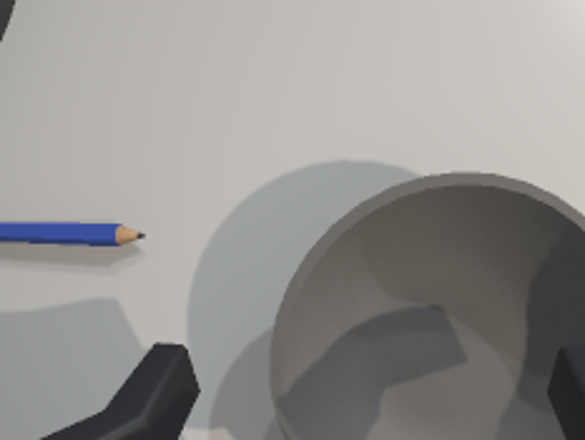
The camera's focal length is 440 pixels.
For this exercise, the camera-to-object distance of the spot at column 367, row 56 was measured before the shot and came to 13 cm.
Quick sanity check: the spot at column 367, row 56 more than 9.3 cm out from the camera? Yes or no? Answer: yes
